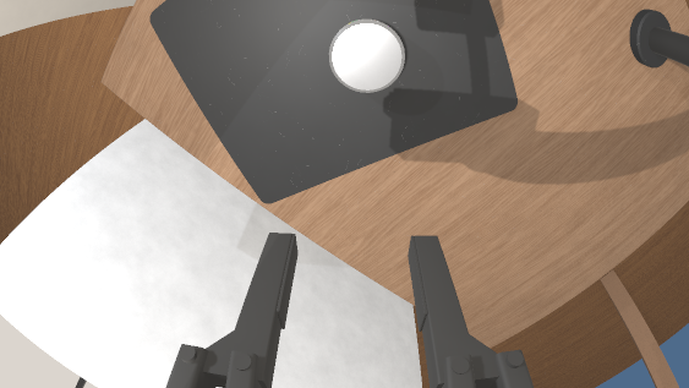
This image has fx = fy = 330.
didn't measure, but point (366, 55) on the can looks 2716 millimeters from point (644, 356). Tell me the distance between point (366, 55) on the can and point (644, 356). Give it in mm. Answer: 1962
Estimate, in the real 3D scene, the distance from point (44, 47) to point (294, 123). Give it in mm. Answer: 1531
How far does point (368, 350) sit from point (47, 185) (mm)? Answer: 1962
